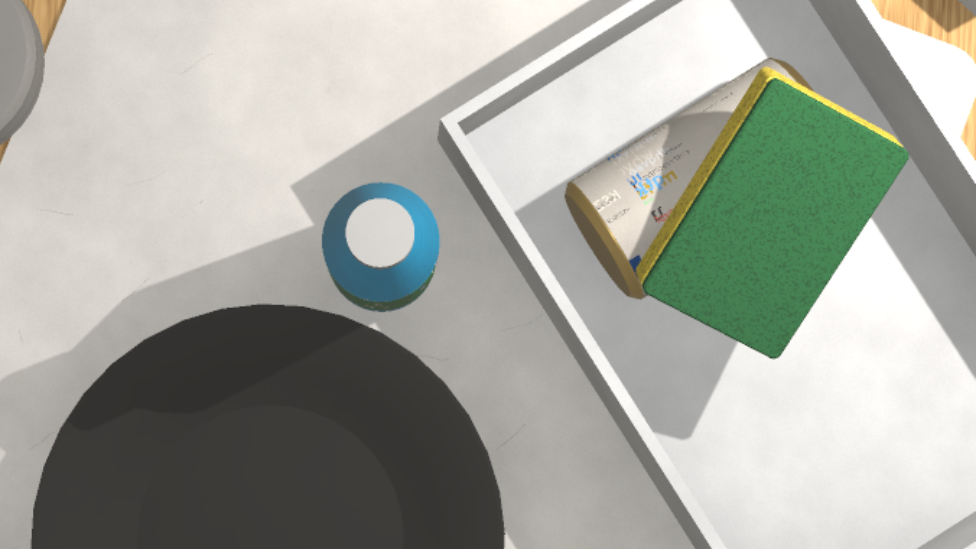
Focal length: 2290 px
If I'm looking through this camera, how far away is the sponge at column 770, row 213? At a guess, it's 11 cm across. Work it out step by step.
Actual span ≈ 7.8 cm
Opposite edges: (697, 169), (840, 259)
Span in pixels = √((840 − 697)² + (259 − 169)²) = 169 px
Depth = focal length × actual span ÷ span in pixels = 2290 × 7.8 ÷ 169 = 105.7 cm
